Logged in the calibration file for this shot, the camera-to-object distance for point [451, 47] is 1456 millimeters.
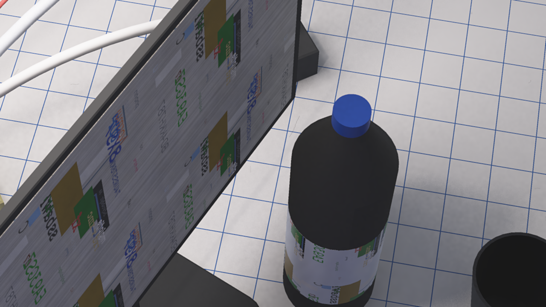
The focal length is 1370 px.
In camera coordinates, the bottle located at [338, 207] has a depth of 1097 millimeters.
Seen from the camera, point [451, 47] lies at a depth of 1456 millimeters.
